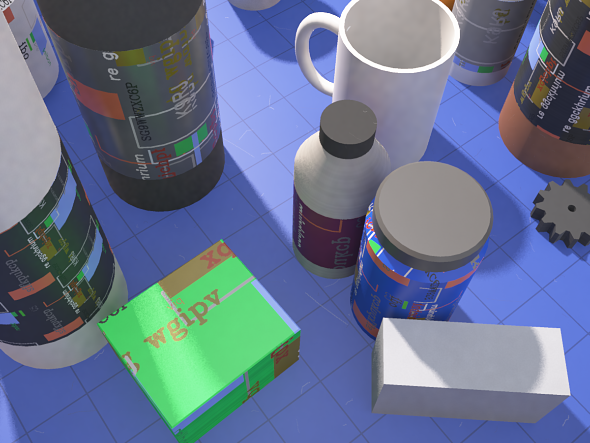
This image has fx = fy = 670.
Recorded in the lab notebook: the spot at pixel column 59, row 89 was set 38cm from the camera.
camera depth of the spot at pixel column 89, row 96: 27.1cm
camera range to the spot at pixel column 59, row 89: 38cm
